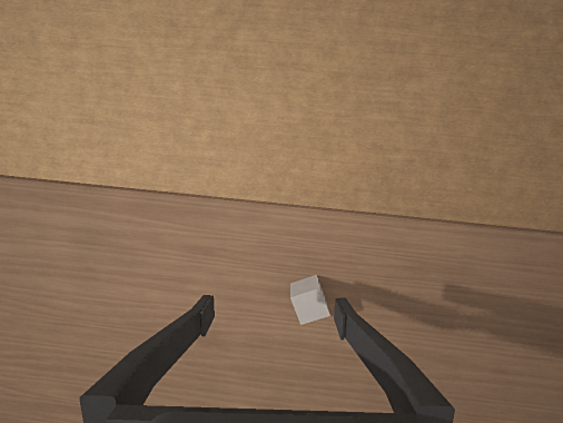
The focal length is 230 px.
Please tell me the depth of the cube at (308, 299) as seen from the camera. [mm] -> I'd say 223 mm.
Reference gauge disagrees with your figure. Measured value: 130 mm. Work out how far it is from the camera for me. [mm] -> It's 130 mm.
